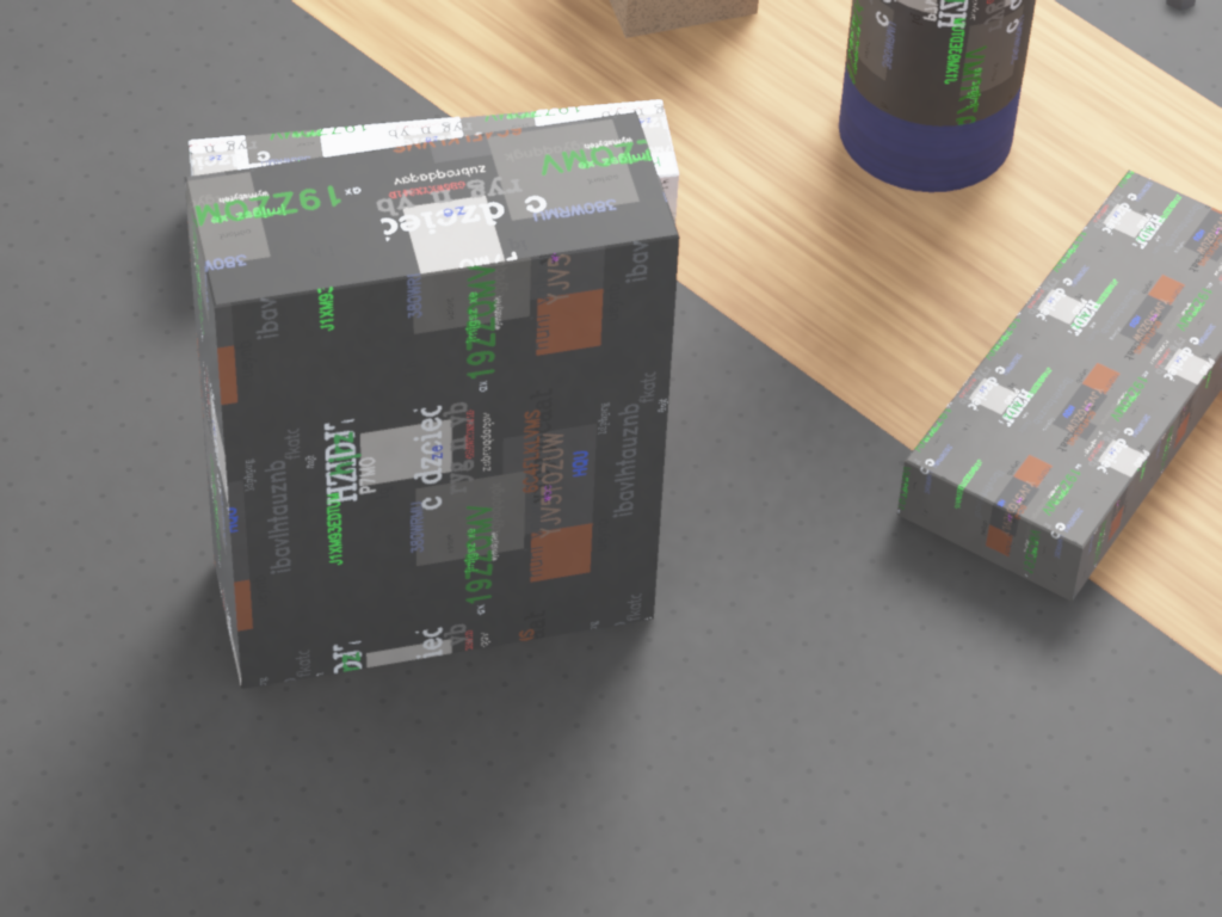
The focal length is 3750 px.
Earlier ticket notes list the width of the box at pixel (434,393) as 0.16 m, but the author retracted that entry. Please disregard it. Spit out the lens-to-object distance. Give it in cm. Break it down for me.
True span ≈ 17.0 cm
Endpoints: (205, 433), (670, 366)
Apparent span = sqrt((670 - 205)^2 + (433 - 366)^2) = 470 px
Depth = focal length * true span / apparent span = 3750 * 17.0 / 470 = 135.6 cm
